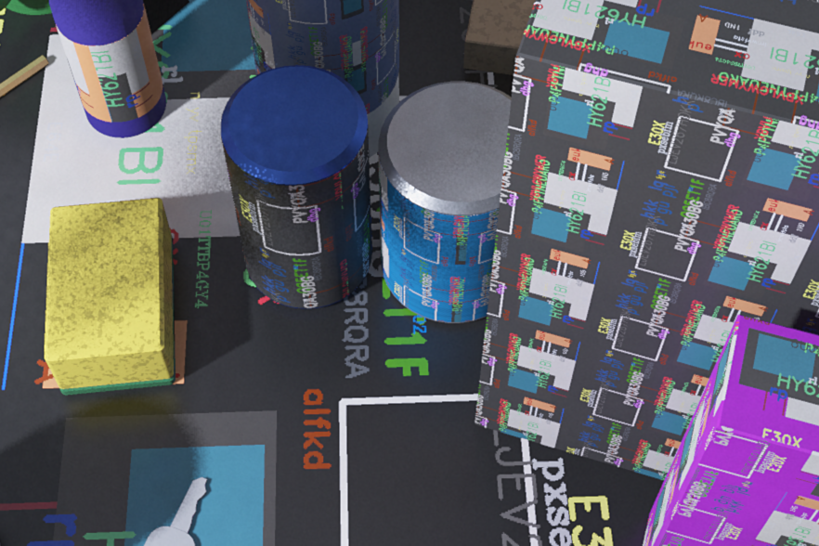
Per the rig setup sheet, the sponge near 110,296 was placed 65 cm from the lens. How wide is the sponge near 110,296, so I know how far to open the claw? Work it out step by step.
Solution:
Distance from the camera = 65.0 cm (your figure)
Edges: (46, 297), (172, 295)
Span in the image = √((172 − 46)² + (297 − 295)²) = 126 px
Focal length ≈ 1350 px
Physical span = distance from the camera × span in the image ÷ focal length = 65.0 × 126 ÷ 1350 = 6.1 cm
